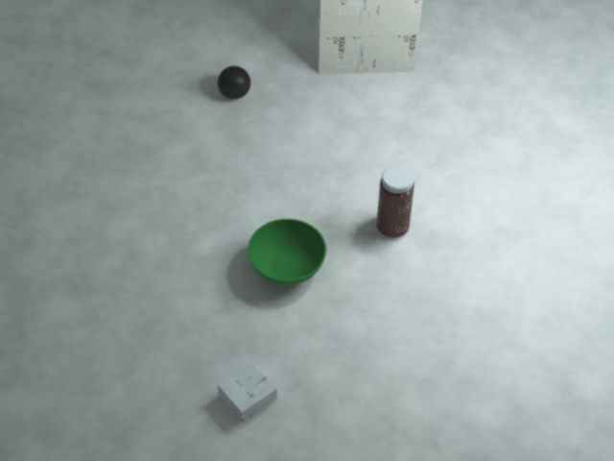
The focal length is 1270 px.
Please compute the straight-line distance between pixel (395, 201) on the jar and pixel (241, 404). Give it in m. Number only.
0.46
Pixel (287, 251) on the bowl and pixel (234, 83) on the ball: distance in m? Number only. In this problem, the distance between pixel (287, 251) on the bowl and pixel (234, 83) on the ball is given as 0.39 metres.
0.39
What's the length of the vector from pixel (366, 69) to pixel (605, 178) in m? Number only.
0.52
